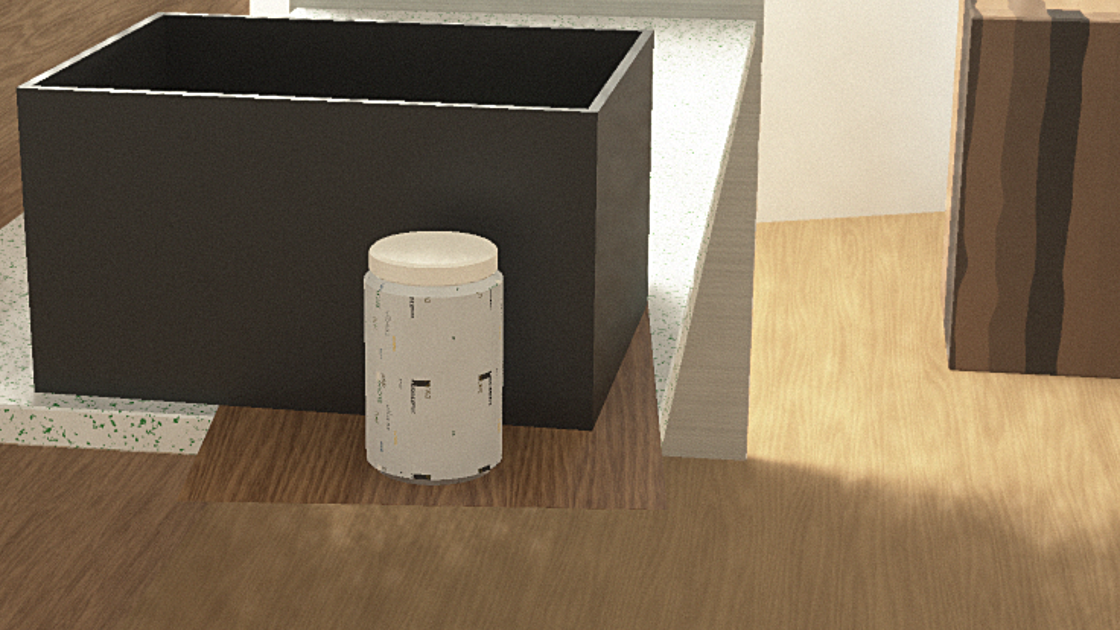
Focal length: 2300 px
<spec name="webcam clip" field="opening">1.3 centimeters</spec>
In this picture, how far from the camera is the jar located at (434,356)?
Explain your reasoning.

Real size: about 8.5 cm
Edge pixels: (365, 358), (501, 358)
Apparent size = 501 - 365 = 136 px
Distance = focal length * real size / apparent size = 2300 * 8.5 / 136 = 143.8 cm
